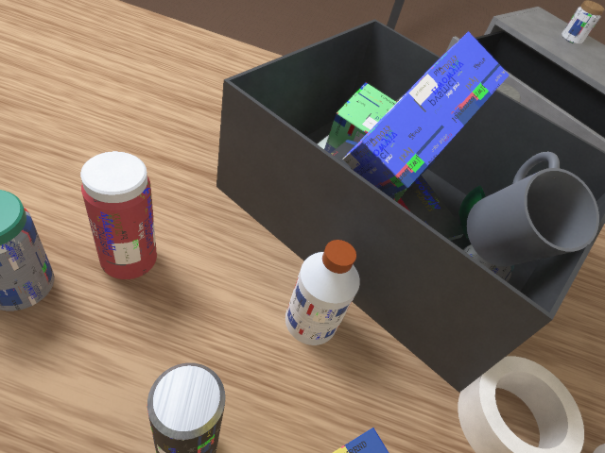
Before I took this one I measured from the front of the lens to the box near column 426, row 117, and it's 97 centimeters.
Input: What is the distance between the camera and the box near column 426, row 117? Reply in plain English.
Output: The camera is 97 centimeters from the box near column 426, row 117.
